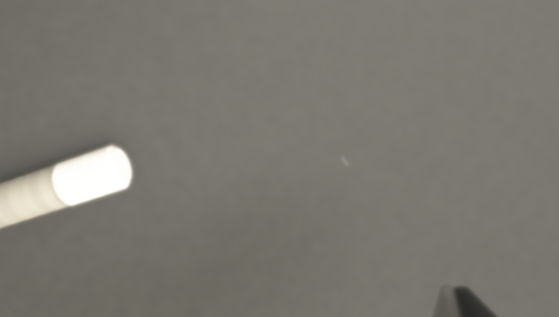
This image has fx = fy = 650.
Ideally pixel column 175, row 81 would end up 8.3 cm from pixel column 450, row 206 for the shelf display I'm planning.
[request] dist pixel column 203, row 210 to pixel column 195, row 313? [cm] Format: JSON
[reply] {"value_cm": 4.1}
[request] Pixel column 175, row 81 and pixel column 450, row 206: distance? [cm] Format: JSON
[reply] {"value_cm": 7}
